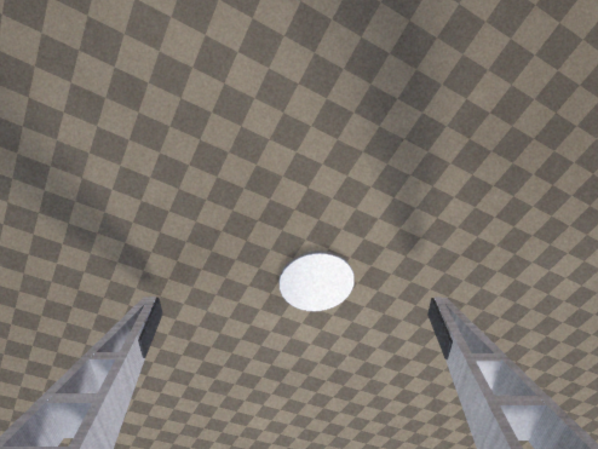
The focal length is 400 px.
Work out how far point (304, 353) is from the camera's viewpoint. About 161 mm.
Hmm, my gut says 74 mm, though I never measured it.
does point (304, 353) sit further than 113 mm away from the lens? Yes.
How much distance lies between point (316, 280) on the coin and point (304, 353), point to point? About 40 mm.
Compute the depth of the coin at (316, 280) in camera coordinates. About 137 mm.
